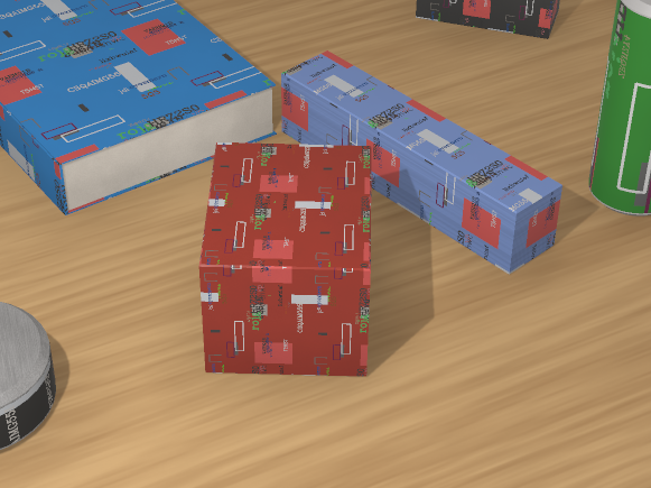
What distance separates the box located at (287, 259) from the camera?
Maybe 72.4 centimetres.
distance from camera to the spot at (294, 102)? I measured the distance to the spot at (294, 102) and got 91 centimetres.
You said it's 91 centimetres.
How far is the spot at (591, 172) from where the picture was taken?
The depth is 88 centimetres.
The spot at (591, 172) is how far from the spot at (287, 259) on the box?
Straight line: 23.8 centimetres.
